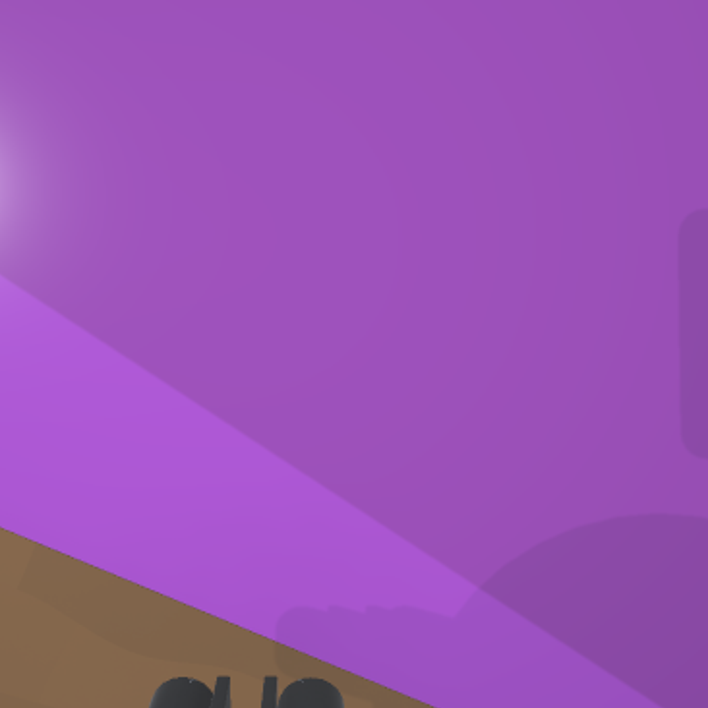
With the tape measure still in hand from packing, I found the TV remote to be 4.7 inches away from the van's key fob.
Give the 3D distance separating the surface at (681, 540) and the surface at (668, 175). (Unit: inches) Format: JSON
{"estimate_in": 2.7}
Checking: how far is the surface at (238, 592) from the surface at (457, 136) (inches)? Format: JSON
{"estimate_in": 3.8}
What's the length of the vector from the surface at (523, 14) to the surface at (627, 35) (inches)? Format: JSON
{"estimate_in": 0.7}
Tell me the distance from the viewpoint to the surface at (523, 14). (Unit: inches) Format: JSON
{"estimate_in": 5.1}
